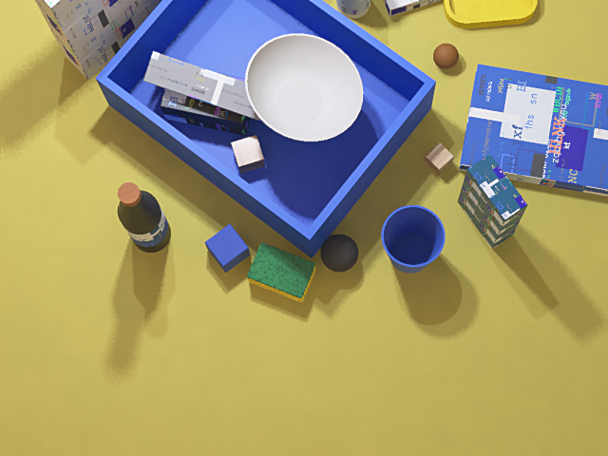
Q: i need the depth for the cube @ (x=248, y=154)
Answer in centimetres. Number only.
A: 209
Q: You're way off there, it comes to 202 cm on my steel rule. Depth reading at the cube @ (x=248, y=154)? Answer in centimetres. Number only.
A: 202
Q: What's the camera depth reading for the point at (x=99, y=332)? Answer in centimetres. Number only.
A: 200
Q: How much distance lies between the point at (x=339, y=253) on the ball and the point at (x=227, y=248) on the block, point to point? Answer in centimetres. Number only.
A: 16
